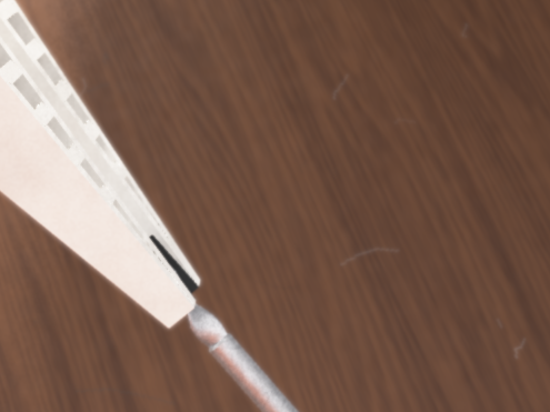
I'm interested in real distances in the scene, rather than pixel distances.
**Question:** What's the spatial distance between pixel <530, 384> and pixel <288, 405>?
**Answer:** 8.2 in

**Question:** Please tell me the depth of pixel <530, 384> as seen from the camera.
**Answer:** 20.8 in

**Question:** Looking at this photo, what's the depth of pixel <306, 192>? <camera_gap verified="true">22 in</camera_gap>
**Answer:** 22 in

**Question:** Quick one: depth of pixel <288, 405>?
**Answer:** 13 in

